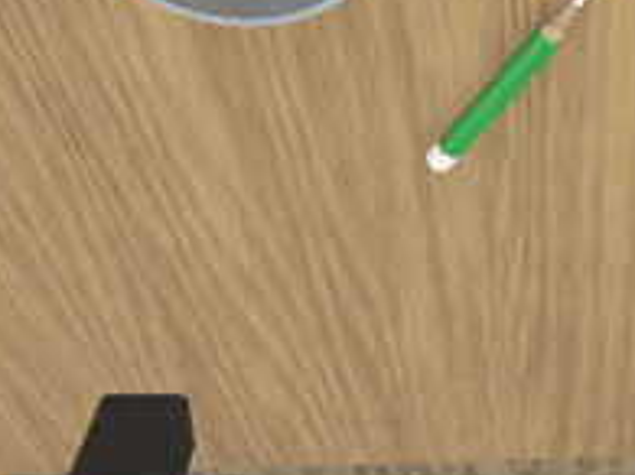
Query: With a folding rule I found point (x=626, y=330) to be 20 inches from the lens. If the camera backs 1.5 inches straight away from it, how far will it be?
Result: 21.5 inches
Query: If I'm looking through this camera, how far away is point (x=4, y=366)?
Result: 22.9 inches
